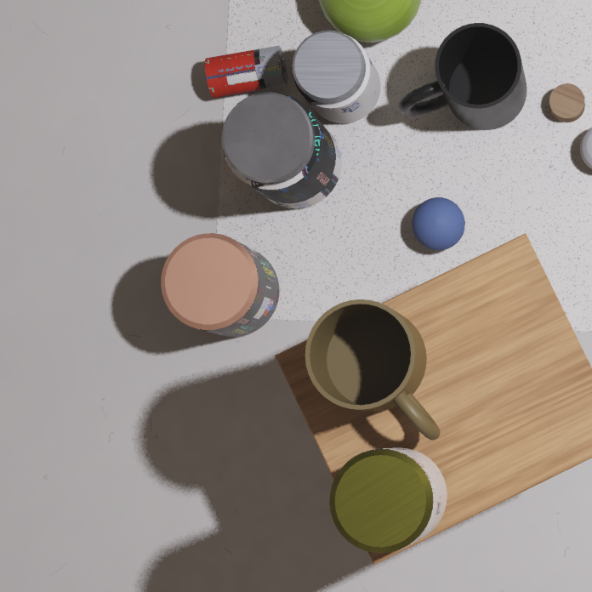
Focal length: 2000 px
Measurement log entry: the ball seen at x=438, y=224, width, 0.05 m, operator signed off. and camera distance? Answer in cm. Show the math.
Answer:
True span = 5.0 cm (from the question)
Opposite edges: (415, 235), (461, 212)
Span in pixels = √((461 - 415)² + (235 - 212)²) = 51 px
Depth = focal length × true span / span in pixels = 2000 × 5.0 / 51 = 196.1 cm
